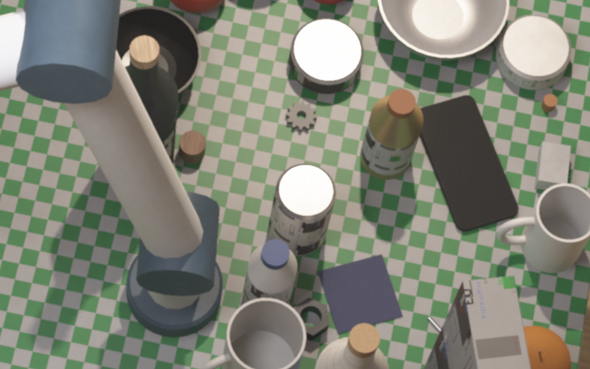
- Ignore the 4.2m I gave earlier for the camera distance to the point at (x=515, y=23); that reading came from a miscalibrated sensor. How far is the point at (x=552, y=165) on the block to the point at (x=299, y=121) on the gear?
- about 0.29m
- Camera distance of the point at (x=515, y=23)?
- about 2.61m
